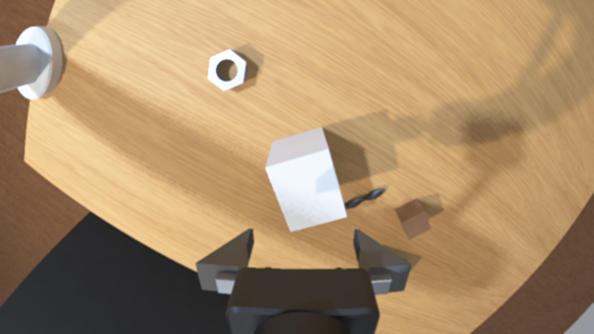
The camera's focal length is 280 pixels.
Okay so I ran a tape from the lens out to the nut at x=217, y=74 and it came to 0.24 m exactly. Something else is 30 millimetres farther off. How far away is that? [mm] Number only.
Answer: 270
